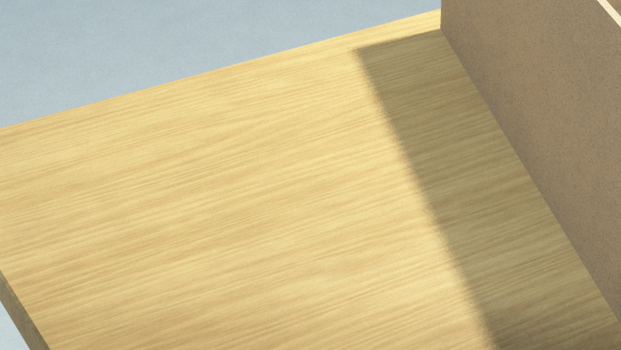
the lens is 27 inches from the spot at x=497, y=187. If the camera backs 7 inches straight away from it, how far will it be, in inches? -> 34
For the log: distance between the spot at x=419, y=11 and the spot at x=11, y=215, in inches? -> 54.9
